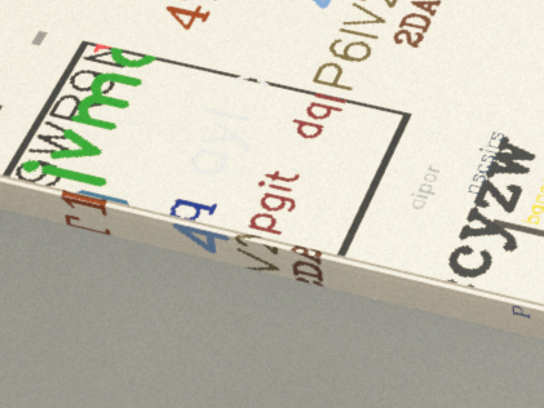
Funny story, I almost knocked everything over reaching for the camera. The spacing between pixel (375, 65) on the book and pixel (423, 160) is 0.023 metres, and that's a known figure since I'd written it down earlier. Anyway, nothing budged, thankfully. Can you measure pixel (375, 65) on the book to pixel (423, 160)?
0.023 metres.

